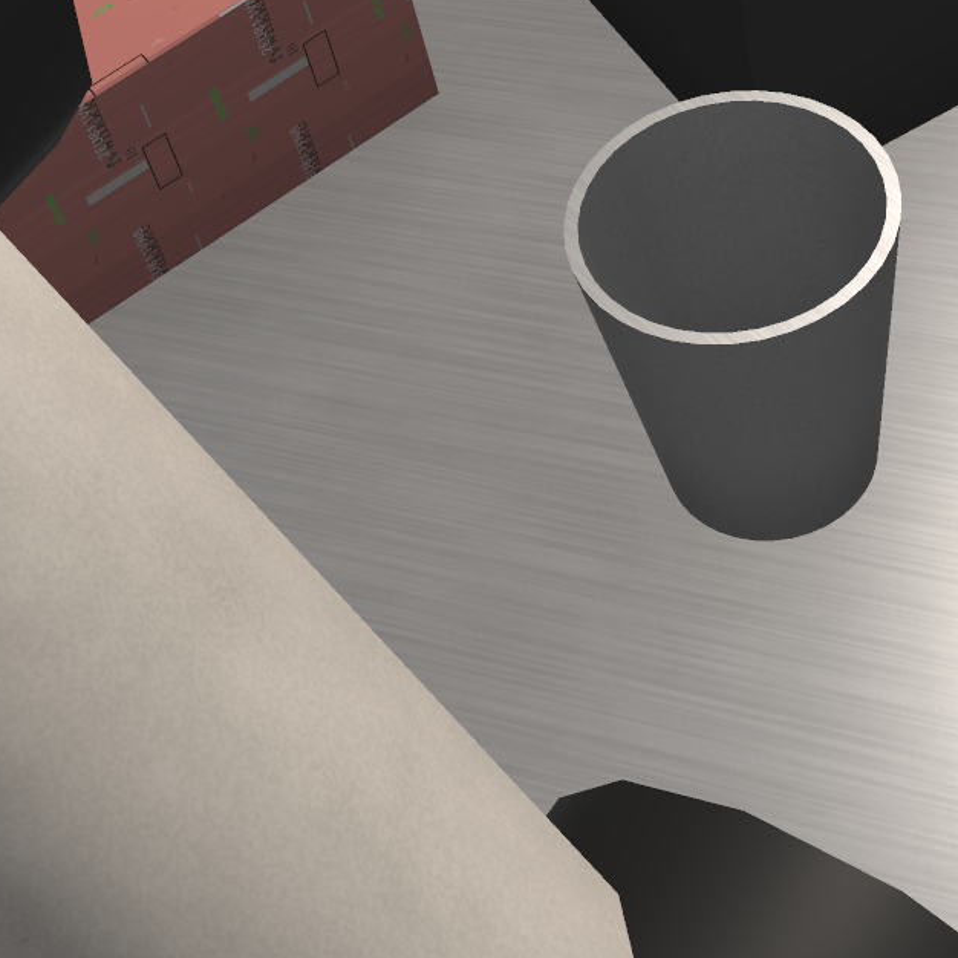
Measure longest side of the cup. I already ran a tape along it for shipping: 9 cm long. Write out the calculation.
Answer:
True size = 9.0 cm (your figure)
So the length is 9.0 cm.
